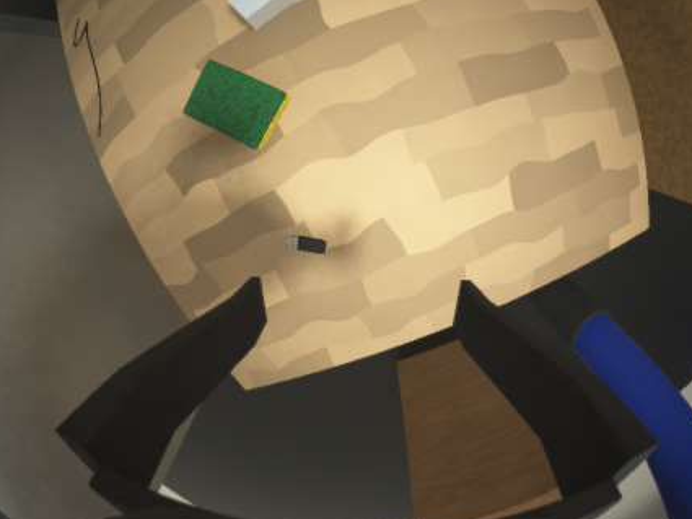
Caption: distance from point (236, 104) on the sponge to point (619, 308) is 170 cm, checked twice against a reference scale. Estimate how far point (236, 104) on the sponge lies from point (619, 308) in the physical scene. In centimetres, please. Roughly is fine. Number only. 170
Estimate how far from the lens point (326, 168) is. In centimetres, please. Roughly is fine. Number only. 22
